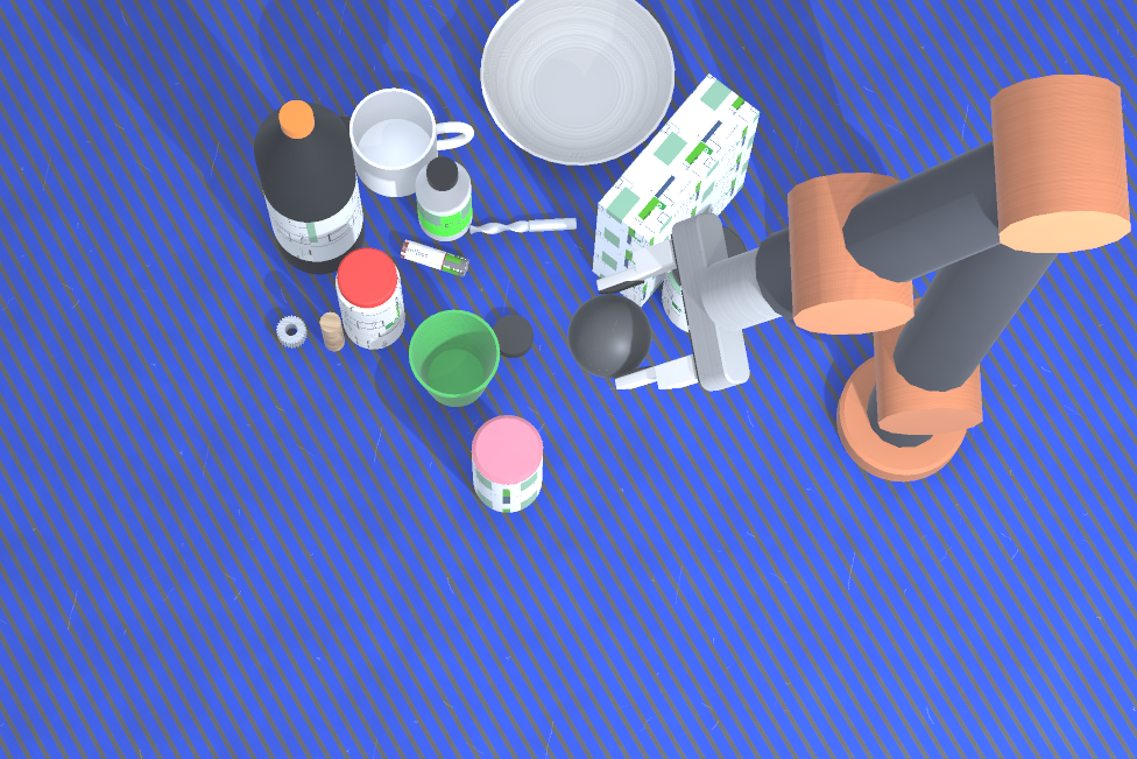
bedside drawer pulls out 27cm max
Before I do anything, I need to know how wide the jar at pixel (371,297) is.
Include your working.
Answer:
Distance ≈ 260.9 cm
Opposite edges: (339, 304), (401, 292)
Size in the image = sqrt((401 - 339)^2 + (304 - 292)^2) = 63 px
Focal length ≈ 2810 px
Real size = distance * size in the image / focal length = 260.9 * 63 / 2810 = 5.8 cm
